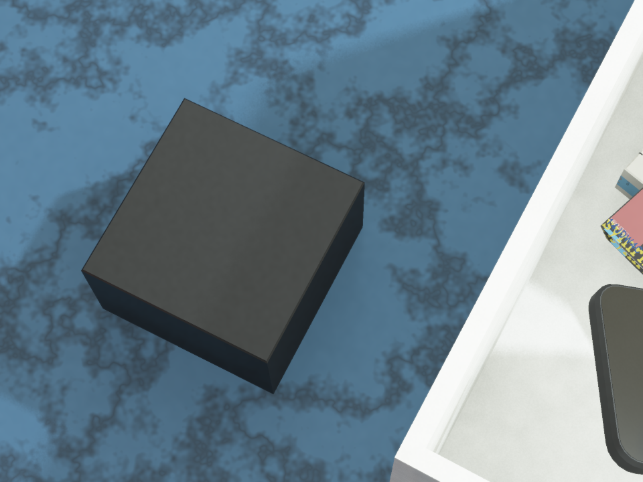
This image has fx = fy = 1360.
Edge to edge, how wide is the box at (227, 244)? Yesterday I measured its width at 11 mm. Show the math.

11 mm can't be right, so I'll go by the picture.
Distance from the camera ≈ 67.6 cm
Opposite edges: (128, 192), (327, 292)
Span in pixels = √((327 − 128)² + (292 − 192)²) = 223 px
True span = distance from the camera × span in pixels ÷ focal length = 67.6 × 223 ÷ 1360 = 11.1 cm
